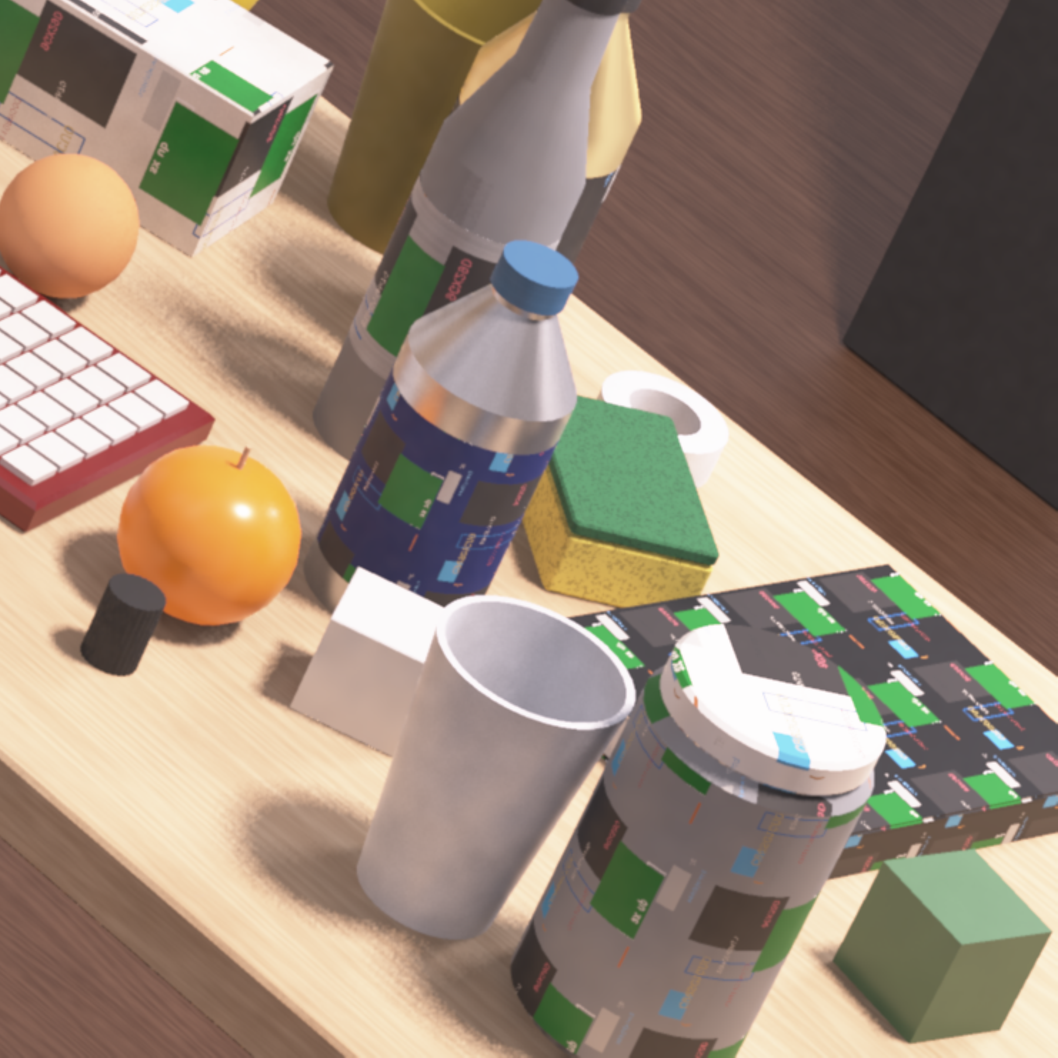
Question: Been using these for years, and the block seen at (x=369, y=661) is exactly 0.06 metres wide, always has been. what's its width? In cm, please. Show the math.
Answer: Actual size ≈ 6.0 cm (from the question)
Answer: 6.0 cm
